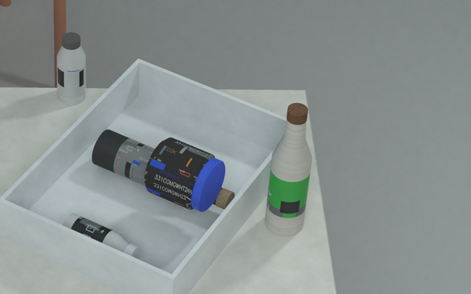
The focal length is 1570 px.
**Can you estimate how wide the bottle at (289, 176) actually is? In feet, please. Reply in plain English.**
About 0.2 feet across.

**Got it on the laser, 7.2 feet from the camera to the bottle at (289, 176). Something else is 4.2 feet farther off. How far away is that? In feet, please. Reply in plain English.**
Going by the figure you gave, it's 11.4 feet.

